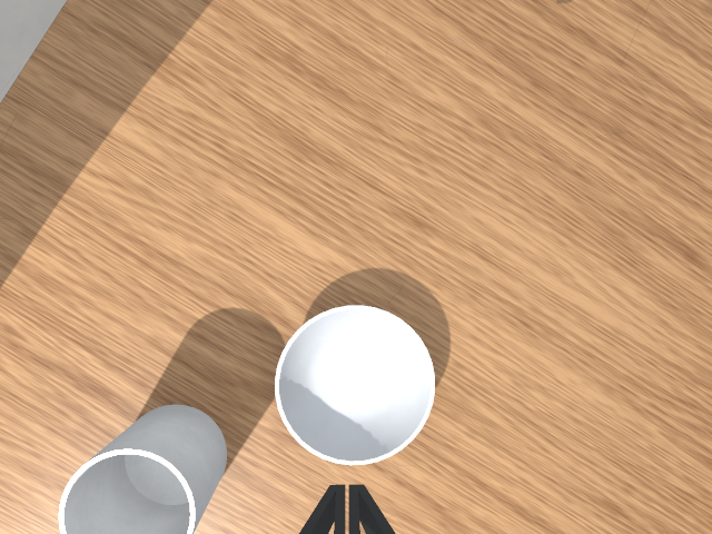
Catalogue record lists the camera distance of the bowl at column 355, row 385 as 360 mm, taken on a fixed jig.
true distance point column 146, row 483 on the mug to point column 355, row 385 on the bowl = 164 mm
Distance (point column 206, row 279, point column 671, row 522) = 396 mm
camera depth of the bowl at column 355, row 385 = 360 mm
